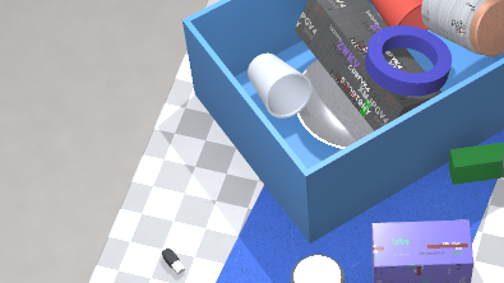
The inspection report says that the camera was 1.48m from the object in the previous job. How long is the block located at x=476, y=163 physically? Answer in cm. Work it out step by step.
Depth ≈ 193.2 cm
Edges: (449, 167), (501, 160)
Apparent size = √((501 - 449)² + (167 - 160)²) = 52 px
Focal length ≈ 1420 px
True size = depth × apparent size / focal length = 193.2 × 52 / 1420 = 7.1 cm
